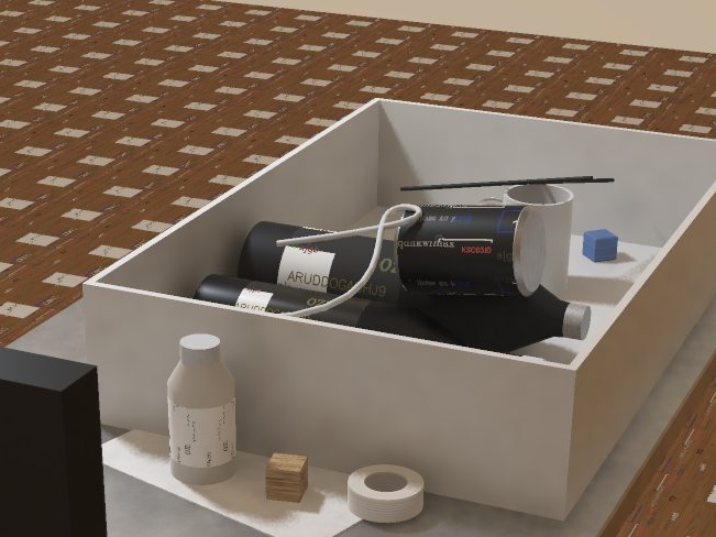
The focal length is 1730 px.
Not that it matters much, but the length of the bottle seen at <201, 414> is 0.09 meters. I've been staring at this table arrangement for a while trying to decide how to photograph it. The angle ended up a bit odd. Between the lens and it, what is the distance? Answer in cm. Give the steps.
Real span = 9.0 cm (your figure)
Opposite edges: (199, 333), (203, 484)
Apparent span = √((203 - 199)² + (484 - 333)²) = 151 px
Distance from the camera = focal length × real span / apparent span = 1730 × 9.0 / 151 = 103.1 cm
